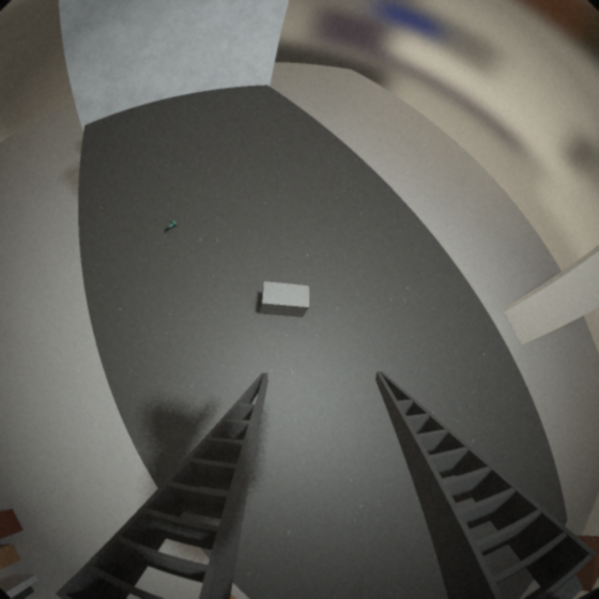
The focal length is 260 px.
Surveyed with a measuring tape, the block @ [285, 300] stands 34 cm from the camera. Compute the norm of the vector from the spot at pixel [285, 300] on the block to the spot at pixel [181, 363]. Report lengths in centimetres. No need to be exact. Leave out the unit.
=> 16
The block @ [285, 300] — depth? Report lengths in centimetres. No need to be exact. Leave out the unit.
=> 34
